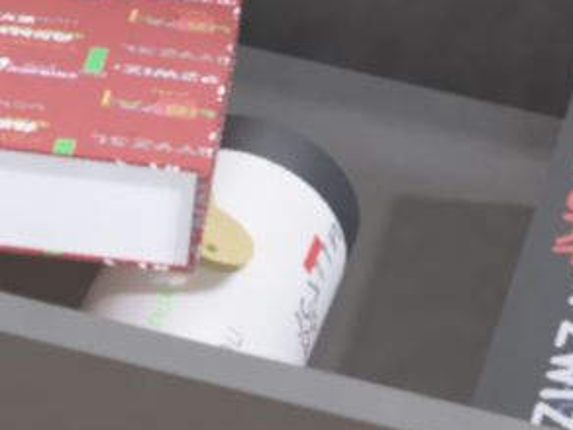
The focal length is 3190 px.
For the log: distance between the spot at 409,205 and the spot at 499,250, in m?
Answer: 0.031 m.
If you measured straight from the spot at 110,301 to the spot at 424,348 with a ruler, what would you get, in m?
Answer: 0.108 m.
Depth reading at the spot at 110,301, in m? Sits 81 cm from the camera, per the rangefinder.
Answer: 0.81 m.
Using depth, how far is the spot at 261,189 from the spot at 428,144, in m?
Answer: 0.115 m.
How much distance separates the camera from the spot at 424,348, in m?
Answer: 0.879 m.
